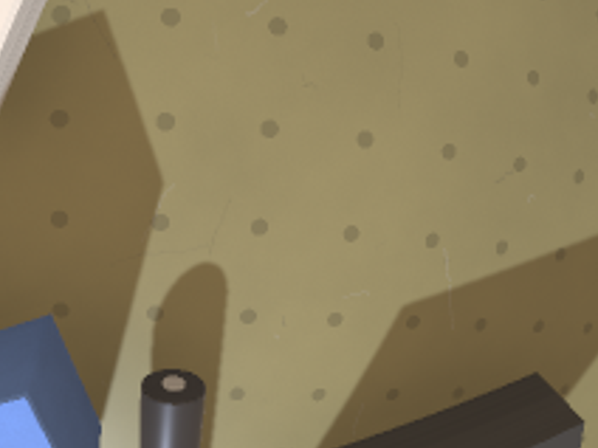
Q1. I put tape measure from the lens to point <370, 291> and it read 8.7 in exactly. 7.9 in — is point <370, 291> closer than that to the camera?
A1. no

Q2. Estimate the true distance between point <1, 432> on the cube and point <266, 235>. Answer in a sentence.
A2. A string stretched from point <1, 432> on the cube to point <266, 235> would measure 4.4 in.

